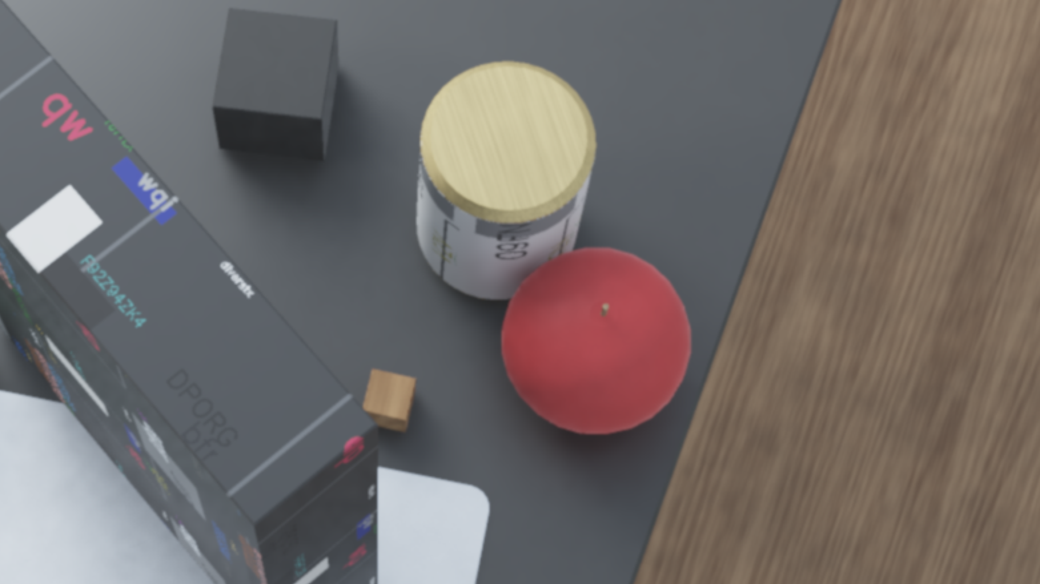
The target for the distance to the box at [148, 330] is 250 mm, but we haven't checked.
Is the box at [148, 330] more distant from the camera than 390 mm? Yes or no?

yes

